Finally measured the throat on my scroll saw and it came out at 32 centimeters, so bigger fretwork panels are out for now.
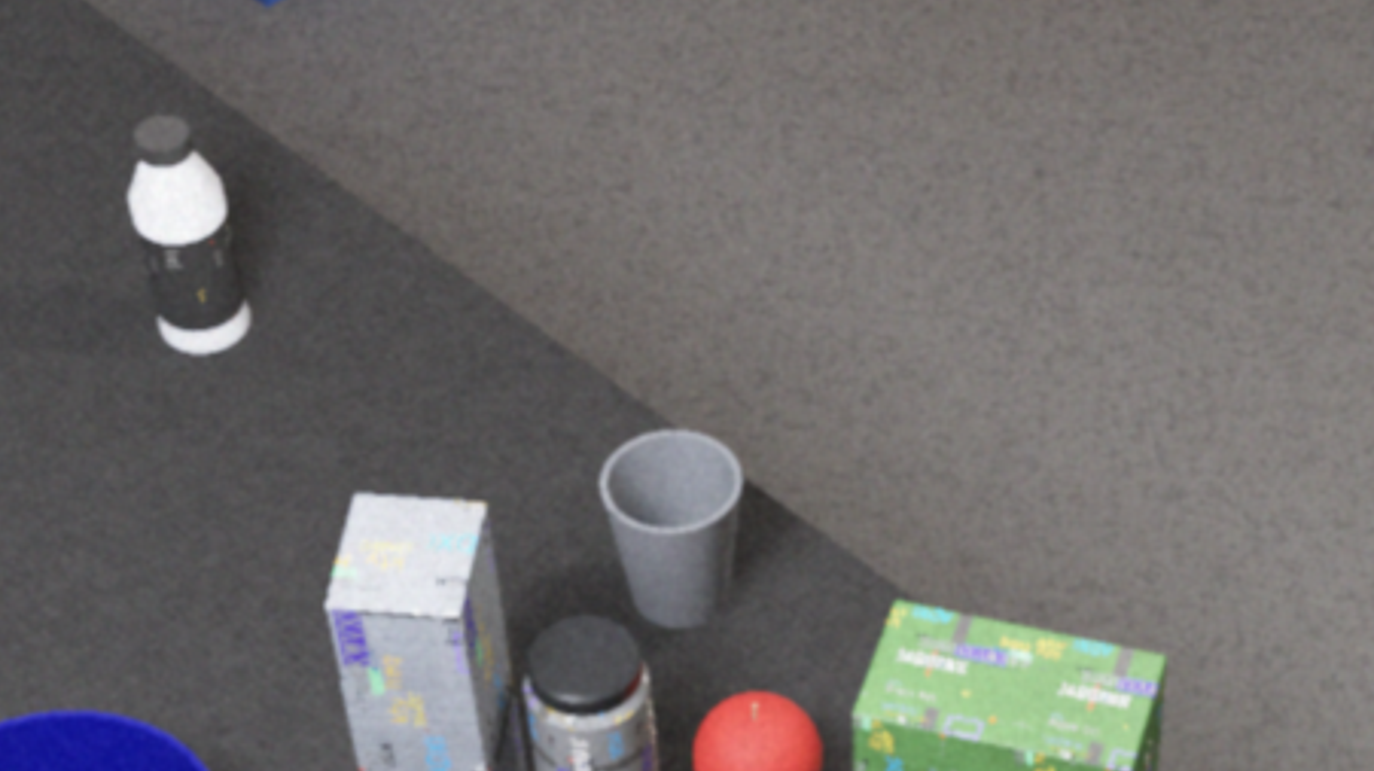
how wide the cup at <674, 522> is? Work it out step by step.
Distance from the camera ~ 180.3 cm
Edge pixels: (613, 528), (735, 528)
Span in the image = 735 - 613 = 122 px
Focal length ~ 3450 px
Physical span = distance from the camera * span in the image / focal length = 180.3 * 122 / 3450 = 6.4 cm
